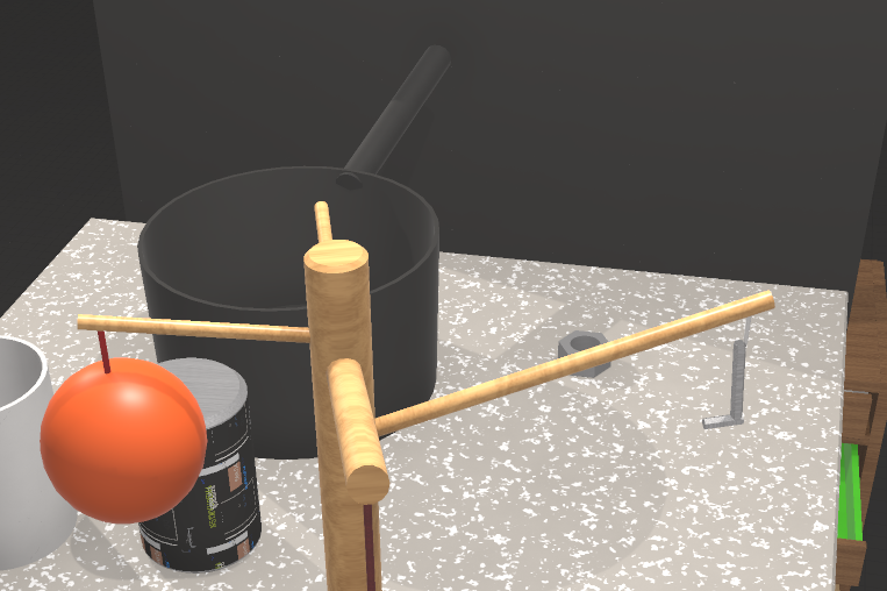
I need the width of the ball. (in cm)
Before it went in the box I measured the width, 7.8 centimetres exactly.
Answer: 7.8cm.
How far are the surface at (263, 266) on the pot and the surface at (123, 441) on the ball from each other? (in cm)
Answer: 65.5cm.
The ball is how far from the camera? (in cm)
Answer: 65.7cm.
